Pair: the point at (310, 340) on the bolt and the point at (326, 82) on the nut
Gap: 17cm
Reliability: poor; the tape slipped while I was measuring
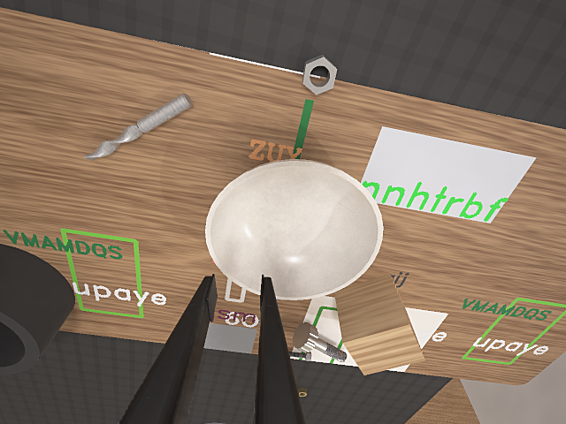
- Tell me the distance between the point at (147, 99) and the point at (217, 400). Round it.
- 34cm.
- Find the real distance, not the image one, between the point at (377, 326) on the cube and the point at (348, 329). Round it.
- 2cm.
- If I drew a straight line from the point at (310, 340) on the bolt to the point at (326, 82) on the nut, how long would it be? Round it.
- 21cm.
